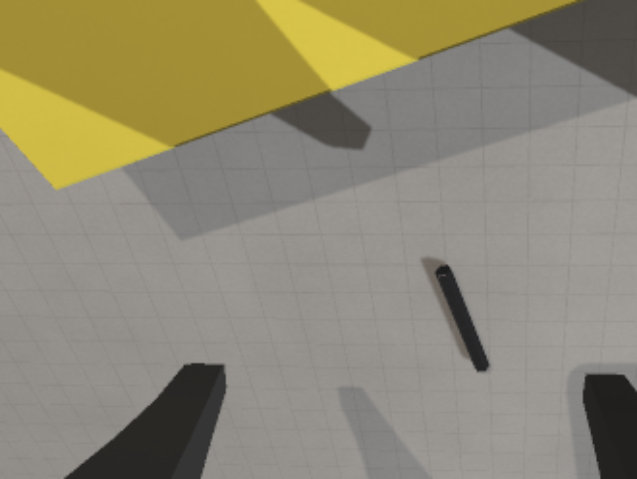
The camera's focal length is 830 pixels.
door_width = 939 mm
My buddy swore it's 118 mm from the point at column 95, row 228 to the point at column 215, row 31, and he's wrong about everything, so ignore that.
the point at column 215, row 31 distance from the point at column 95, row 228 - 74 mm
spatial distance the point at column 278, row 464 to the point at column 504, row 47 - 134 mm
